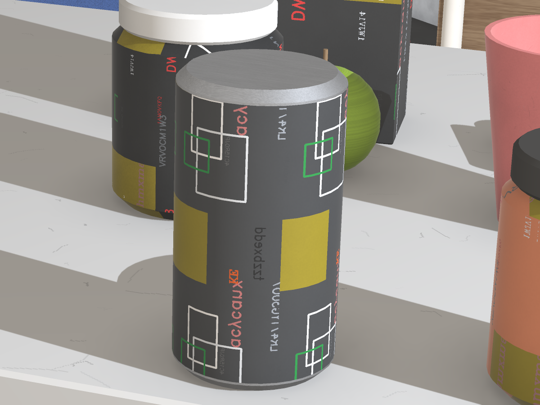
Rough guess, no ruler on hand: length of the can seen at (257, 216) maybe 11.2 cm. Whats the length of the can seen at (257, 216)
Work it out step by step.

Depth: about 64.2 cm
Opposite edges: (257, 390), (262, 49)
Size in pixels = sqrt((262 - 257)^2 + (390 - 49)^2) = 341 px
Focal length: about 1640 px
Real size = depth * size in pixels / focal length = 64.2 * 341 / 1640 = 13.3 cm
